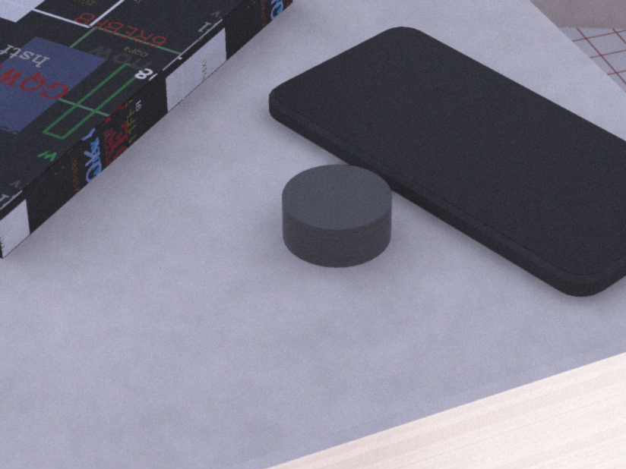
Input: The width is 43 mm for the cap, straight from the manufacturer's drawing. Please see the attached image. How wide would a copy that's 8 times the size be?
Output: 344 mm
